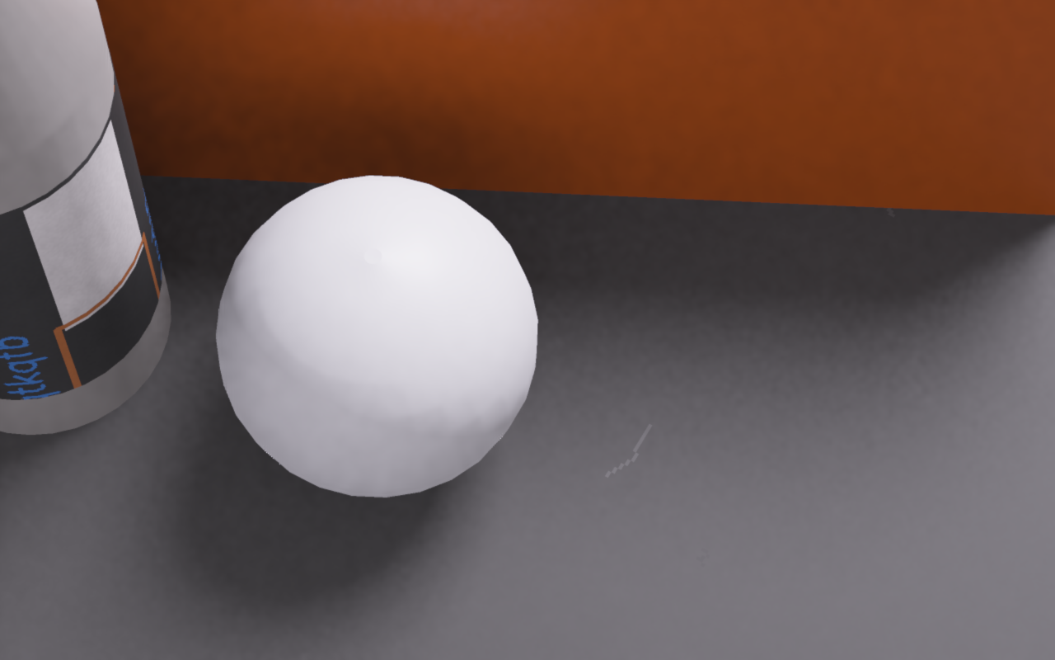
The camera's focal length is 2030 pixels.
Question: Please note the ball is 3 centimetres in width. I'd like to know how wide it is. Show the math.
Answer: Real span = 3.0 cm (as stated)
Answer: 3.0 cm
